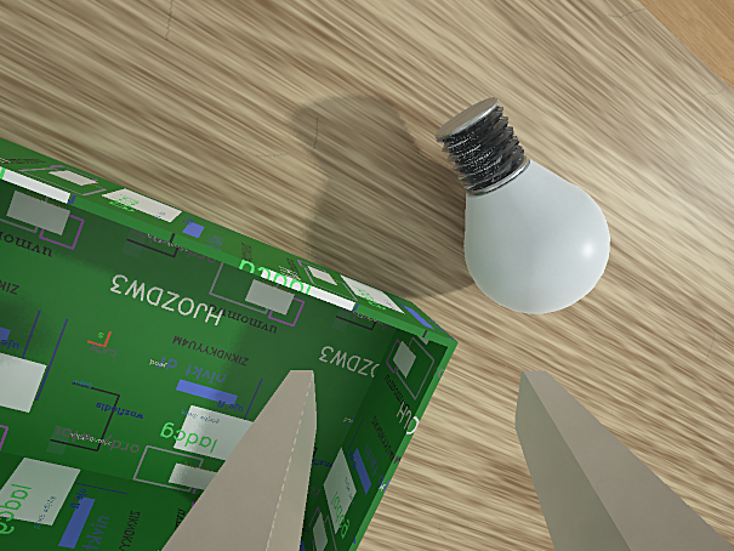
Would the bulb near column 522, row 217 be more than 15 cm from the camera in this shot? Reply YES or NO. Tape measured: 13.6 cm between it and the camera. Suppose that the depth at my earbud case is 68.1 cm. NO
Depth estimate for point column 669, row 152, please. around 18.6 cm
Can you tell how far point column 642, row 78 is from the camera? around 17.6 cm
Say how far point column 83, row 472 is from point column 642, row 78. around 23.6 cm
